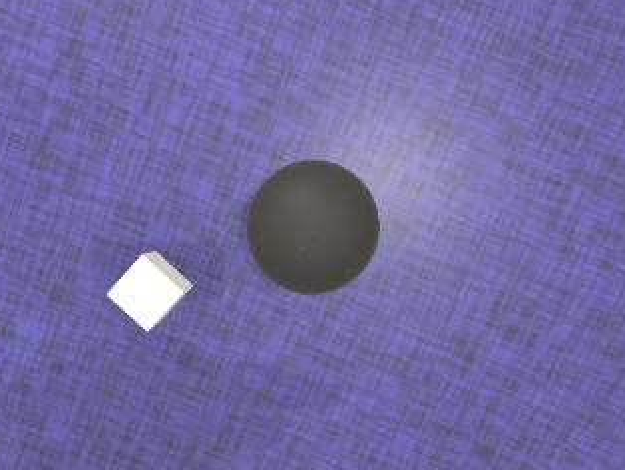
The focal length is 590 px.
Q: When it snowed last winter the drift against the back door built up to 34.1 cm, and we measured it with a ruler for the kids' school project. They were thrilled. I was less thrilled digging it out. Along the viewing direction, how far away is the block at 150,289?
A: 30.1 cm.
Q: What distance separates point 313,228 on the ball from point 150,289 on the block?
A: 9.8 cm.
